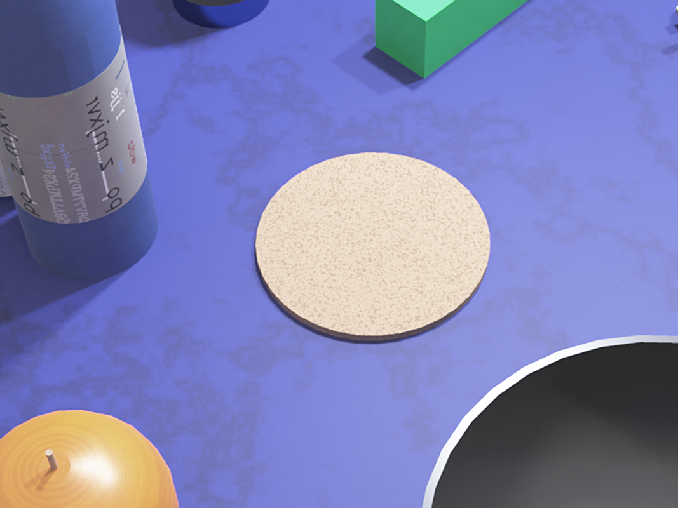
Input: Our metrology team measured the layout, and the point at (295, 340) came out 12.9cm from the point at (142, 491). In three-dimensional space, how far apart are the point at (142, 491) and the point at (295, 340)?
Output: 12.9cm
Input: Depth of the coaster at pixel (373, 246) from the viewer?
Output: about 62.7cm
